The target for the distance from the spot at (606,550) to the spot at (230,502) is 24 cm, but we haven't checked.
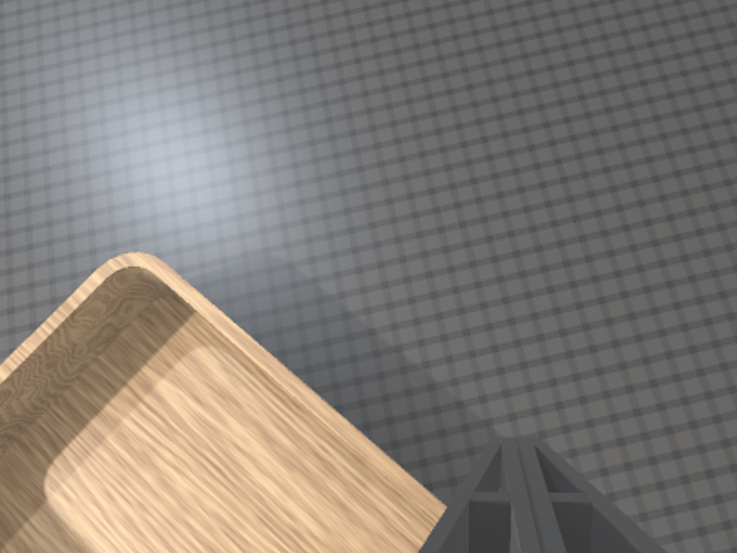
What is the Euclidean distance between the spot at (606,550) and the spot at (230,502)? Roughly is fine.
18 cm
